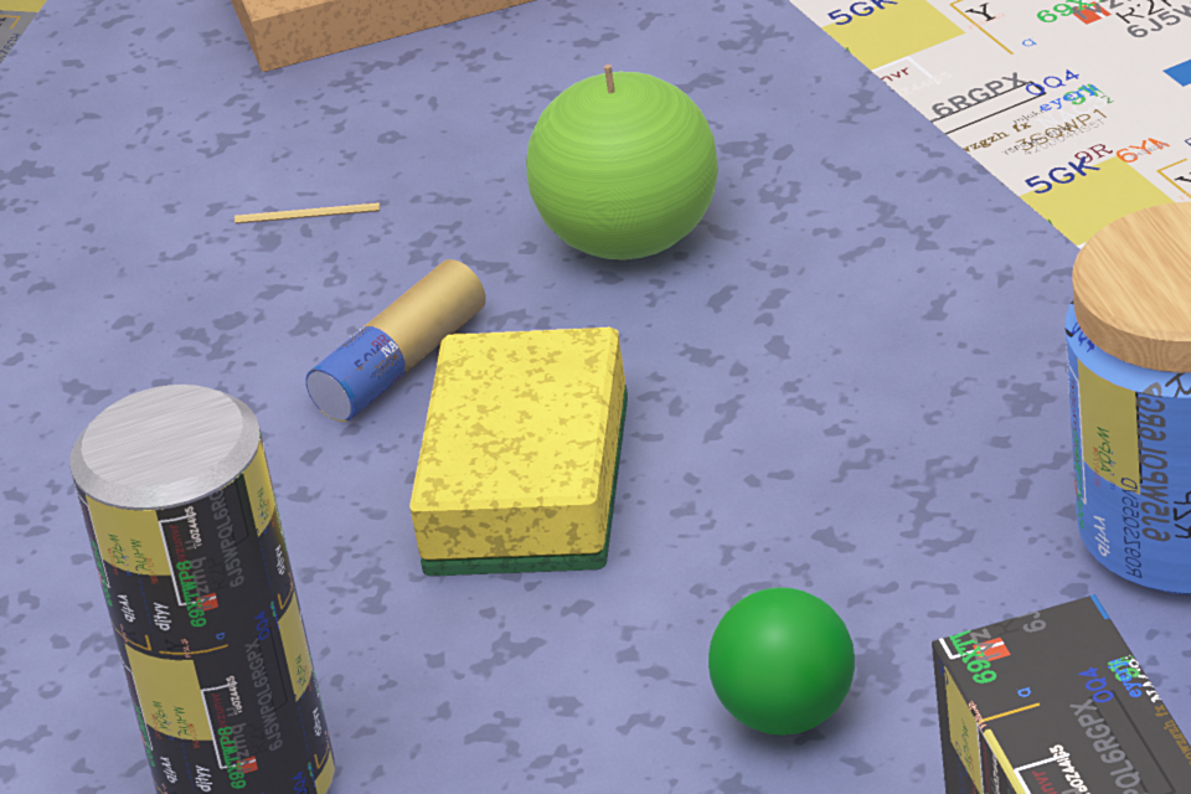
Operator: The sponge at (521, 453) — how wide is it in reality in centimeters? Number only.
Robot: 6.6
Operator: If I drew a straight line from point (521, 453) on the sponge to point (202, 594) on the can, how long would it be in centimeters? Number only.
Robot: 17
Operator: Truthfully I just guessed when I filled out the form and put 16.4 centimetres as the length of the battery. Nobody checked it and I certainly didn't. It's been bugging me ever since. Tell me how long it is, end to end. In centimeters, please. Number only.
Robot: 7.3
